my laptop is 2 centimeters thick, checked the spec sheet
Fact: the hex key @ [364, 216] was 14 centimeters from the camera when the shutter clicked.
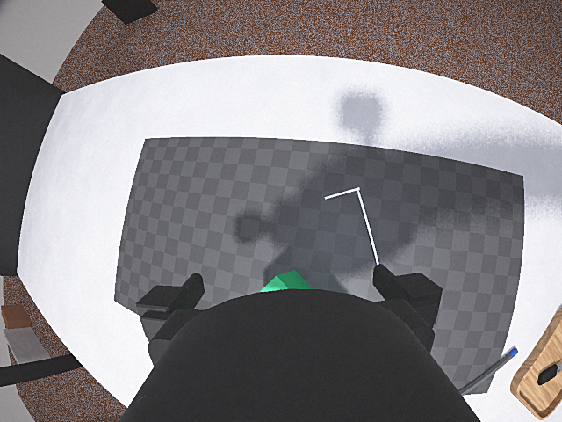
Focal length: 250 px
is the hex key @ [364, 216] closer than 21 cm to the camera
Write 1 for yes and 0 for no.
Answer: 1
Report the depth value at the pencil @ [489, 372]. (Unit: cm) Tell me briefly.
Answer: Depth: 9.7 cm.
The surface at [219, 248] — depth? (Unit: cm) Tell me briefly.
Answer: 16.3 cm from the camera.
